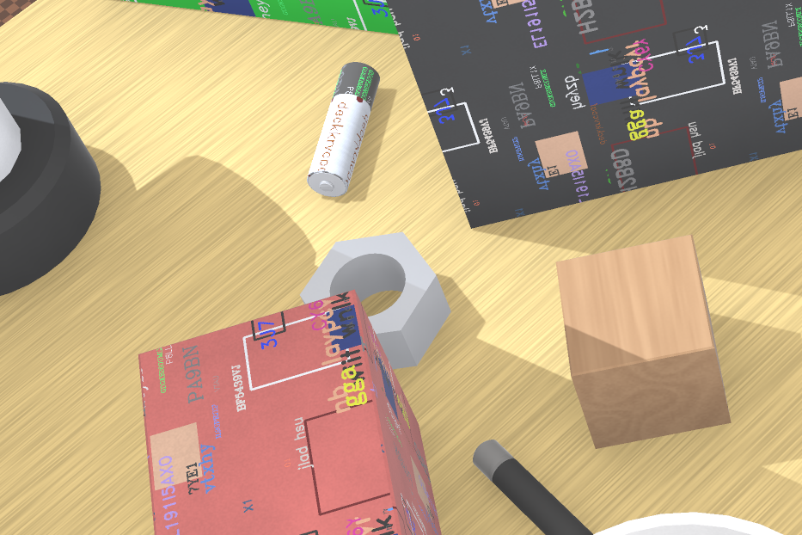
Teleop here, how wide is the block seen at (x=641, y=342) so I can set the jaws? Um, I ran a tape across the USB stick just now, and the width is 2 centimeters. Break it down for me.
Distance from the camera: about 51.6 cm
Opposite edges: (568, 357), (712, 328)
Size in pixels = sqrt((712 - 568)^2 + (357 - 328)^2) = 147 px
Focal length: about 1830 px
Physical size = distance from the camera * size in pixels / focal length = 51.6 * 147 / 1830 = 4.1 cm
